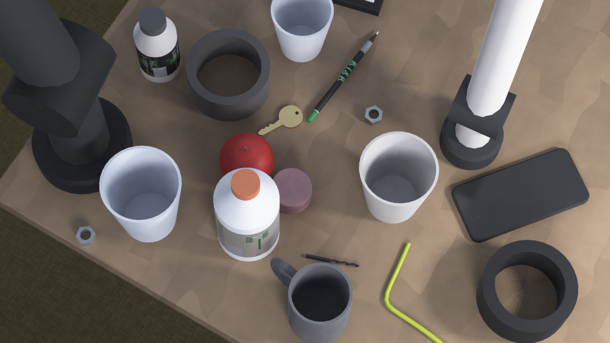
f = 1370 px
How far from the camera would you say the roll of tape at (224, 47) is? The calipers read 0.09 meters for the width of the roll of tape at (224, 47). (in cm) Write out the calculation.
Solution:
Actual size ≈ 9.0 cm (given)
Opposite edges: (186, 75), (270, 75)
Apparent size = 270 - 186 = 84 px
Distance = focal length · actual size / apparent size = 1370 · 9.0 / 84 = 146.8 cm
